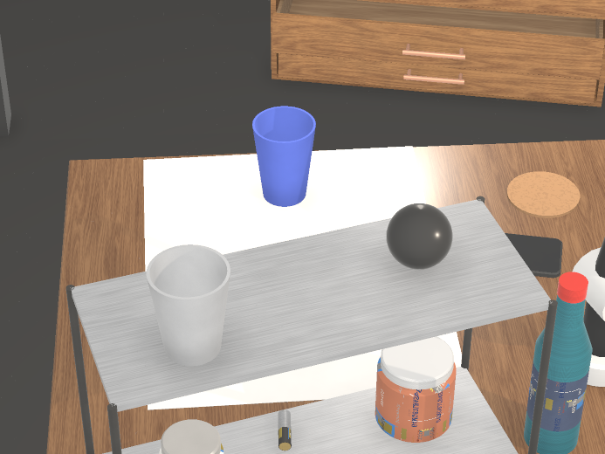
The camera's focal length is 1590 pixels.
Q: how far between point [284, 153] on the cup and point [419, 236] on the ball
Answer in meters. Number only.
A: 0.5
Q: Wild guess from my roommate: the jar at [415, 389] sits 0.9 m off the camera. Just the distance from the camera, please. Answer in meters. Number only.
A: 1.7
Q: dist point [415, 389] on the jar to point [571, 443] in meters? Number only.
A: 0.2
